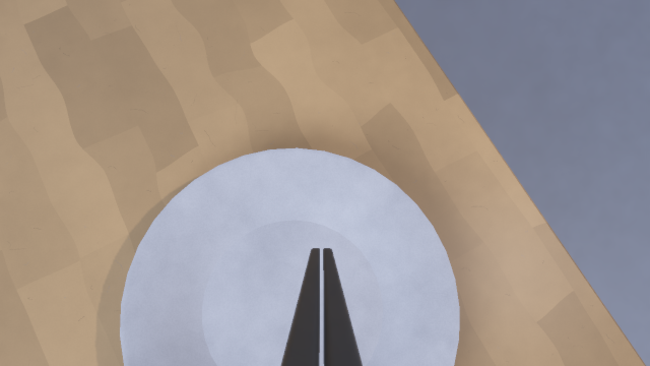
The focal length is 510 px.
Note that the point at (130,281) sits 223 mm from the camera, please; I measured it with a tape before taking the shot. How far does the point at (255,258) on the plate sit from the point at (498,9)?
I get 803 mm.
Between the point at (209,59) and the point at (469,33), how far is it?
697 mm
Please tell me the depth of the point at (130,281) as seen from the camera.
You said it's 223 mm.
